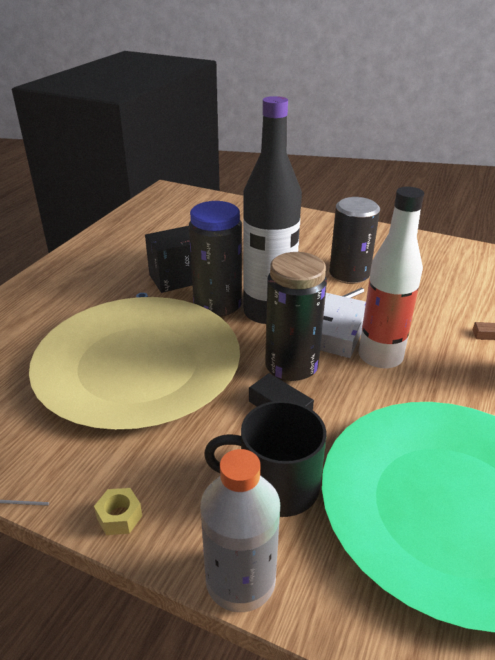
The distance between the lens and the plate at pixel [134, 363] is 29.9 inches.
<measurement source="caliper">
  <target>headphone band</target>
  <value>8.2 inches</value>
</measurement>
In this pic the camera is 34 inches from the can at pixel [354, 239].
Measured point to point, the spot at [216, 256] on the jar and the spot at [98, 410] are 10 inches apart.
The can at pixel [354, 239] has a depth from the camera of 34 inches.
